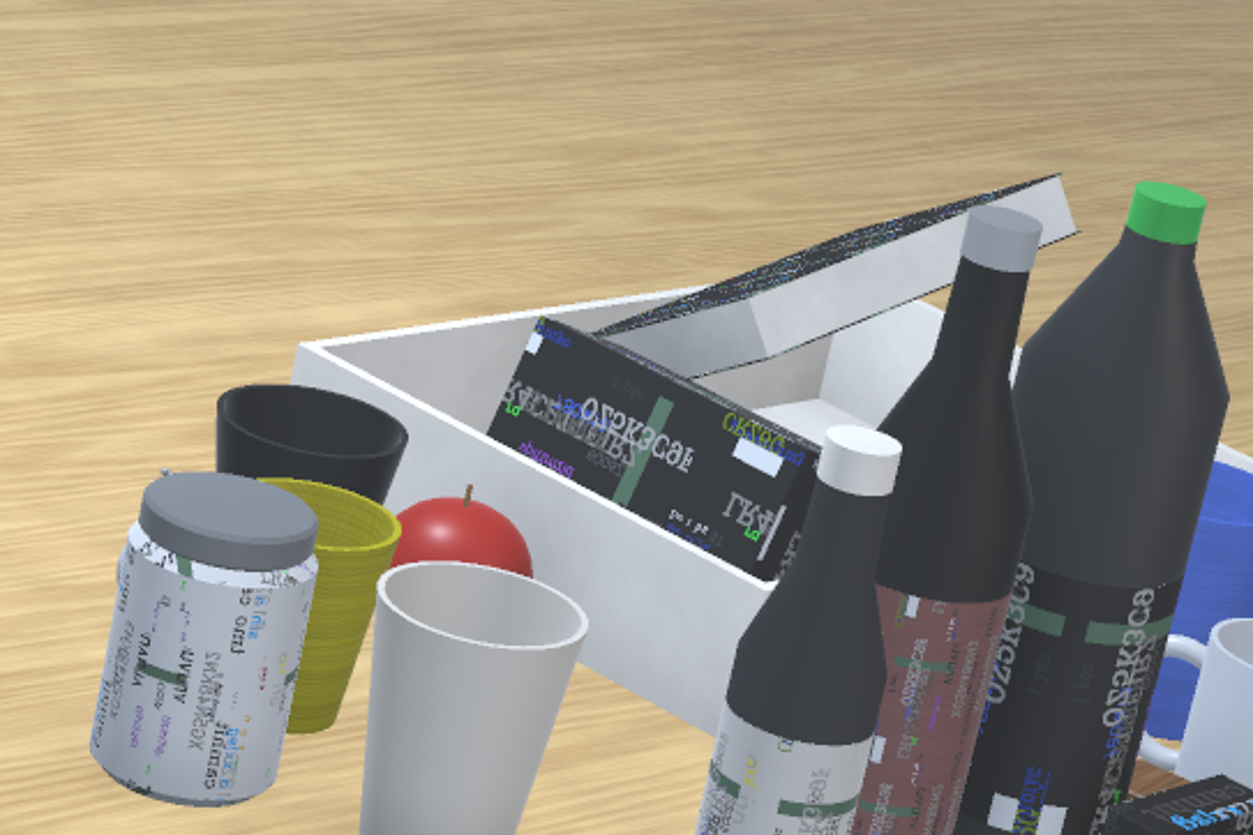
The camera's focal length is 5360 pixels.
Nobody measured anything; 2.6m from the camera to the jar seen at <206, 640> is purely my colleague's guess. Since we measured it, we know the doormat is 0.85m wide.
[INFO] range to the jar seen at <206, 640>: 2.1m
